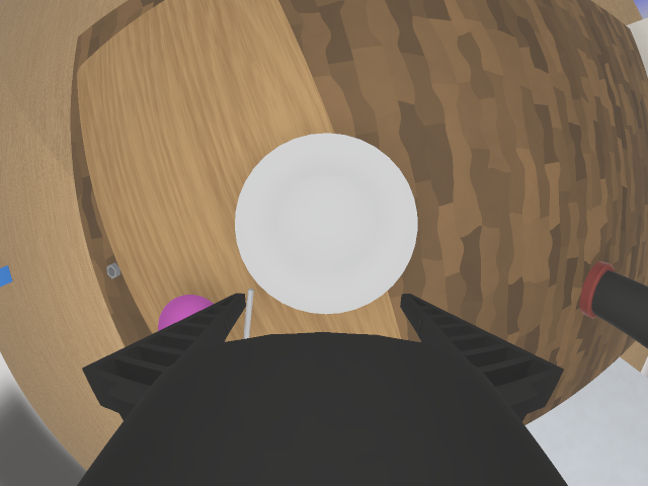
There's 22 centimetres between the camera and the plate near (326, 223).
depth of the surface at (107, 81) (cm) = 18.6
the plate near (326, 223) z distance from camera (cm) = 22
